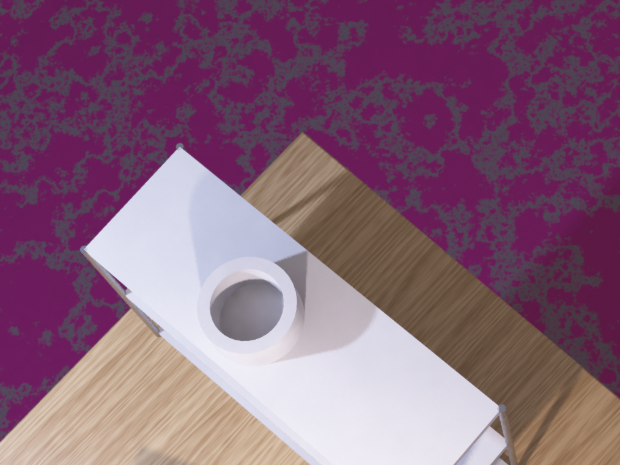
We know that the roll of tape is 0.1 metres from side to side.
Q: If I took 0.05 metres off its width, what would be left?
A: 0.05 metres
